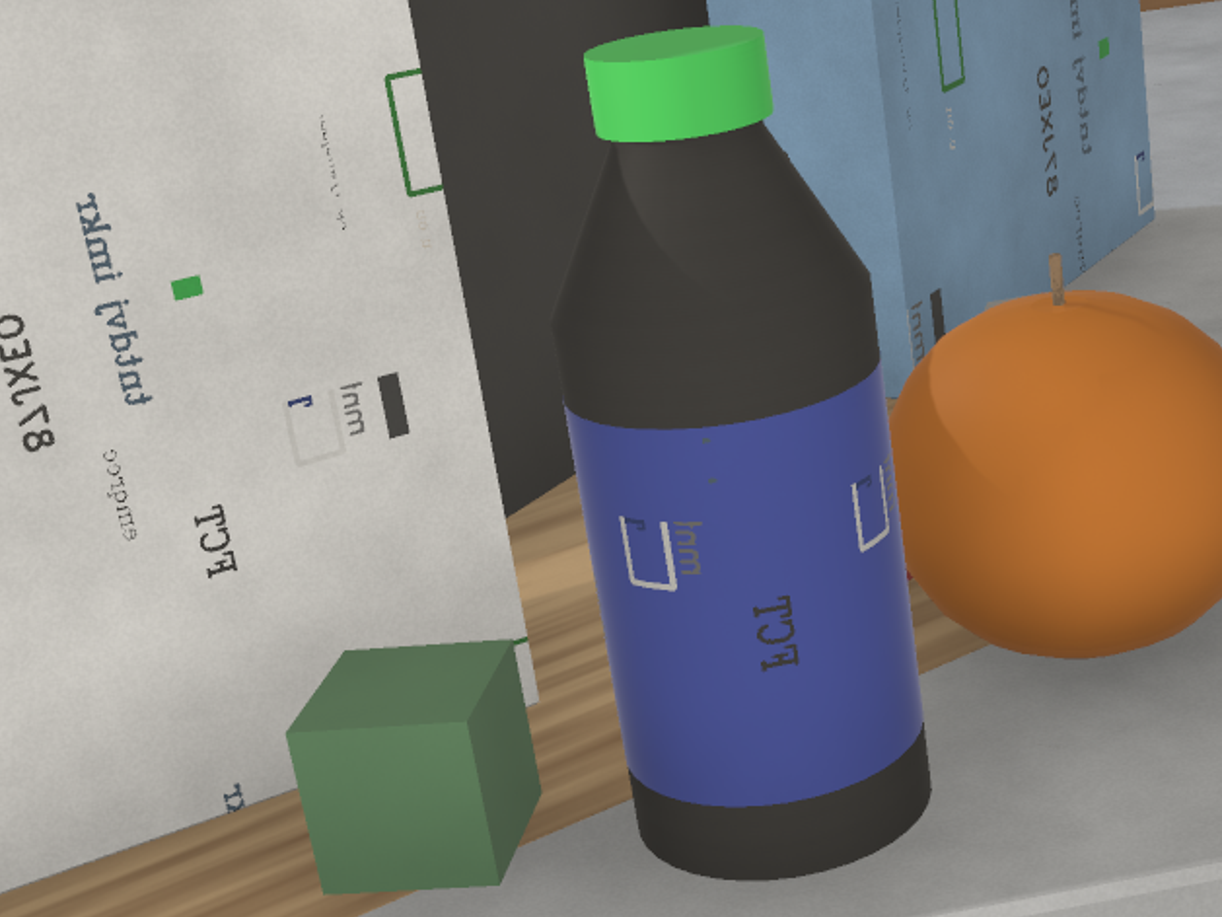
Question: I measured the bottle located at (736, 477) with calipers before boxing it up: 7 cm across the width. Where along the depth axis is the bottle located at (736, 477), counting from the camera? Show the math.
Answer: True span = 7.0 cm (from the question)
Edge pixels: (578, 479), (887, 427)
Span in the image = √((887 - 578)² + (479 - 427)²) = 313 px
Focal length ≈ 2130 px
Distance = focal length · true span / span in the image = 2130 · 7.0 / 313 = 47.6 cm
